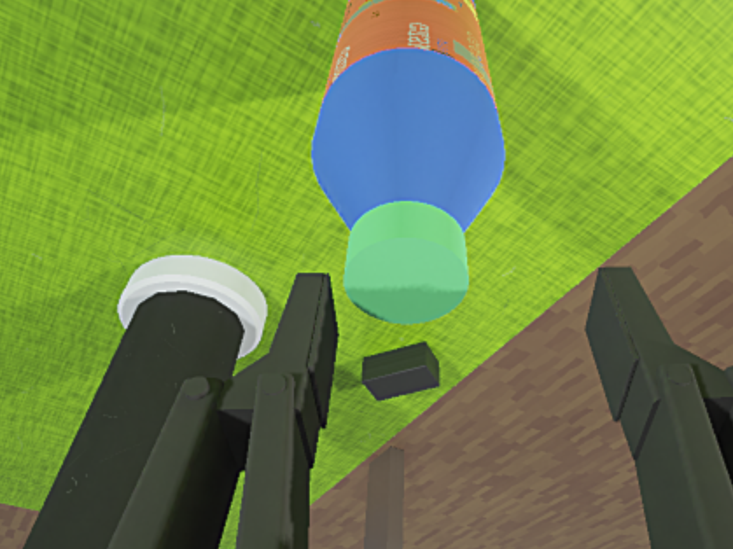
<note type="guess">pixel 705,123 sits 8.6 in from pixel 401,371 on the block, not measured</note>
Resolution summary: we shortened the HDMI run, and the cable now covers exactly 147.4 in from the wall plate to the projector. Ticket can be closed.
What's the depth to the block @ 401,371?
I'd say 16.3 in.

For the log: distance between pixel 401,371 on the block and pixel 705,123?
That's roughly 9.9 in.

